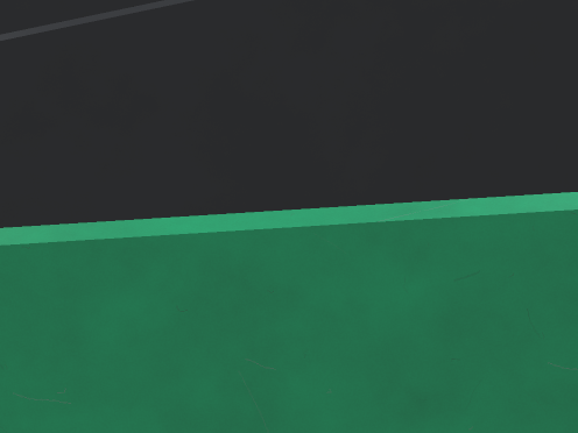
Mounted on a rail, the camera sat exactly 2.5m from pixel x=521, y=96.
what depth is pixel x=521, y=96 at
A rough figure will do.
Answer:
2.5m
